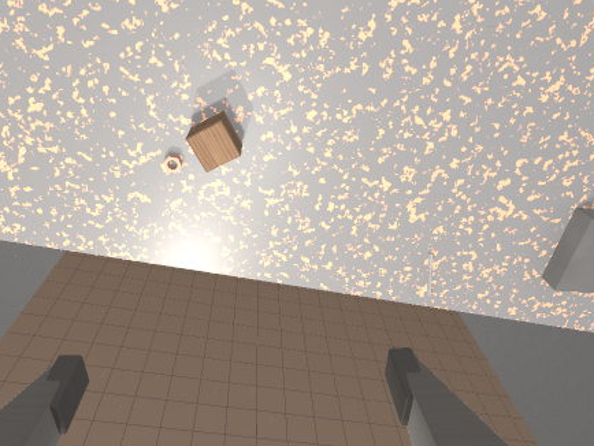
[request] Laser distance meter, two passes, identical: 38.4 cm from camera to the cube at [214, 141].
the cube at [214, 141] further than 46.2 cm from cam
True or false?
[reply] false
